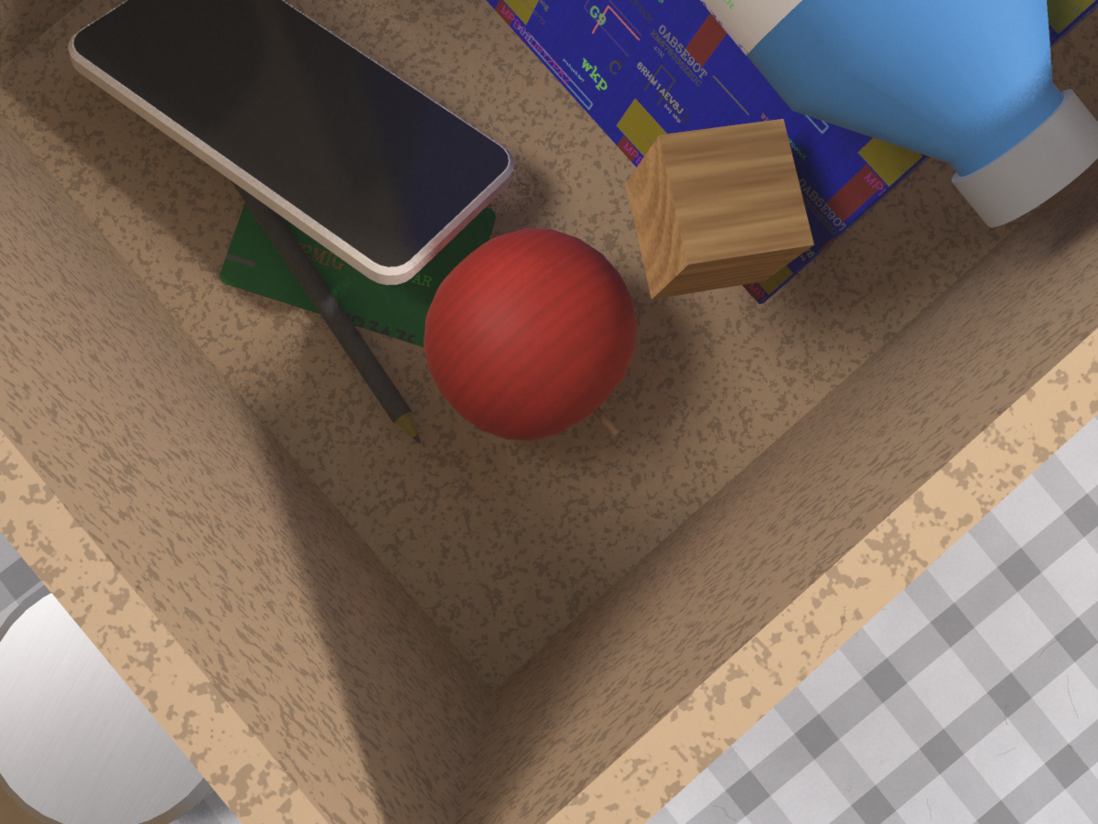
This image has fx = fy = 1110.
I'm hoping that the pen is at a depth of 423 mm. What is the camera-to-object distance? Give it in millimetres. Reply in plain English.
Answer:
That's 381 mm.
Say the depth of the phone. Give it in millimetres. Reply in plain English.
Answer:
361 mm or so.
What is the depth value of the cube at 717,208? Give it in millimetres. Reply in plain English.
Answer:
Maybe 294 mm.
